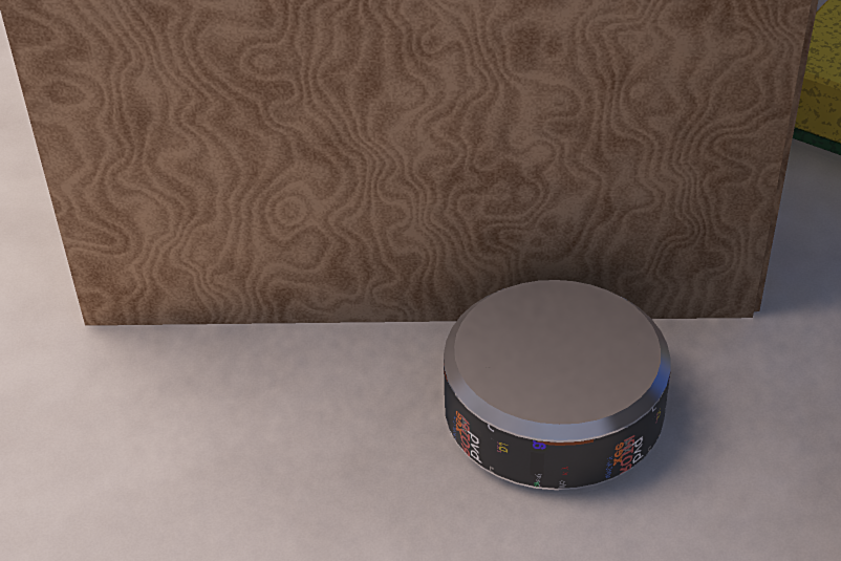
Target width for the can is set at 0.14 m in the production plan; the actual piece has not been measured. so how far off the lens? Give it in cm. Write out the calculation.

Real size: about 8.2 cm
Endpoints: (444, 384), (668, 384)
Size in the image = 668 - 444 = 224 px
Focal length: about 1390 px
Distance from the camera = focal length * real size / size in the image = 1390 * 8.2 / 224 = 50.9 cm
